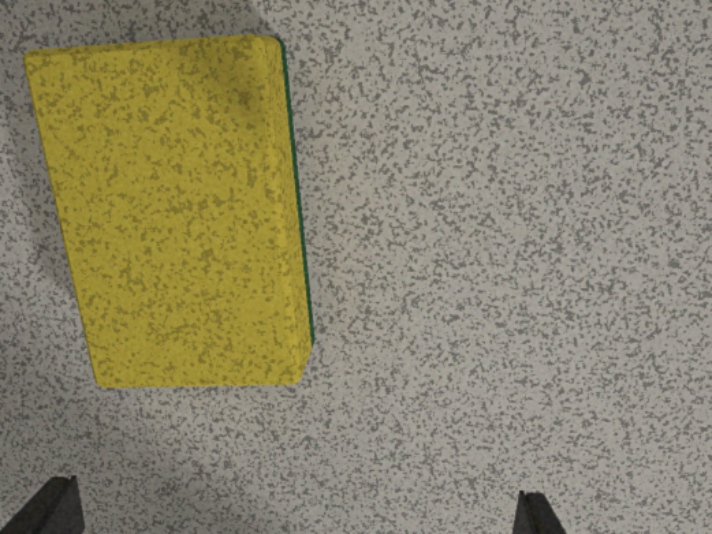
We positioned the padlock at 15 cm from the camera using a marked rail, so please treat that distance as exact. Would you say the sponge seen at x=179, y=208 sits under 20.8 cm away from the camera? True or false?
true
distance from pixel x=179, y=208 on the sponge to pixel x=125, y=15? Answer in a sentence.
It's about 6.5 cm.
